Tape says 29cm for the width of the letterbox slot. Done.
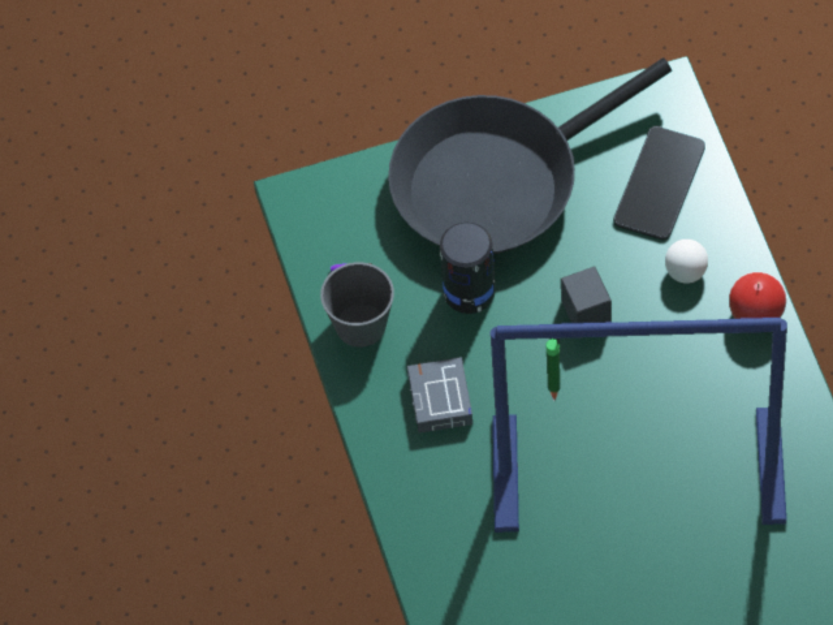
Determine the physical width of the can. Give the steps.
Distance from the camera ~ 480.2 cm
Endpoints: (441, 269), (493, 266)
Apparent size = sqrt((493 - 441)**2 + (269 - 266)**2) = 52 px
Focal length ~ 3840 px
Physical size = distance from the camera * apparent size / focal length = 480.2 * 52 / 3840 = 6.5 cm
